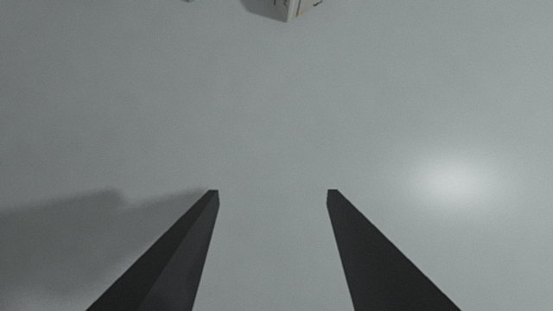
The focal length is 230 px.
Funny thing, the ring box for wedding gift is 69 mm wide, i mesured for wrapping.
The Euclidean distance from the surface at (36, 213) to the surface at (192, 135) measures 114 mm.
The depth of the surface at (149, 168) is 162 mm.
